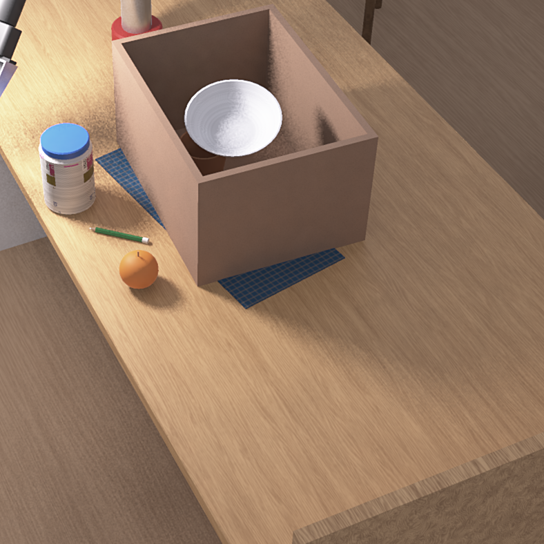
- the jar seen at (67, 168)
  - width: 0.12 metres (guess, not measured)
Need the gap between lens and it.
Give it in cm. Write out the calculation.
True span ≈ 8.8 cm
Edge pixels: (41, 170), (93, 167)
Span in pixels = √((93 - 41)² + (170 - 167)²) = 52 px
Focal length ≈ 1290 px
Distance from the camera = focal length × true span / span in pixels = 1290 × 8.8 / 52 = 218.3 cm
